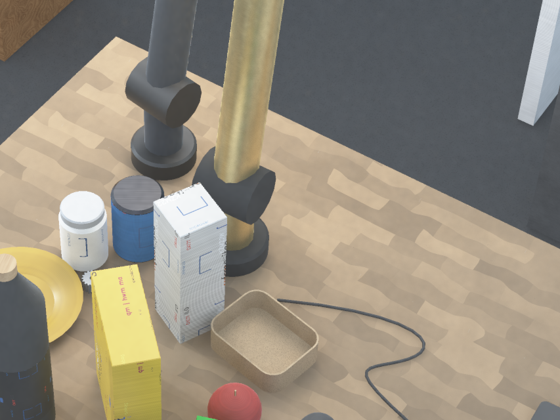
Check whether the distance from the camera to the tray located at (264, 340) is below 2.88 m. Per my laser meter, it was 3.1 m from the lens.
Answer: no
